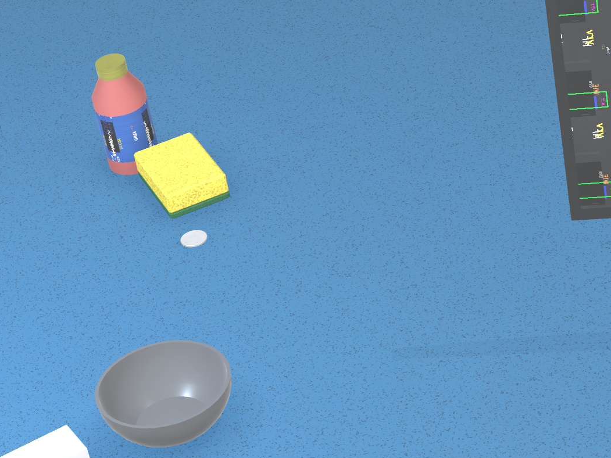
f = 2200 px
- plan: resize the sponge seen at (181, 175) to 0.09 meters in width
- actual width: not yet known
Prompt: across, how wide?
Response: About 0.07 meters across.

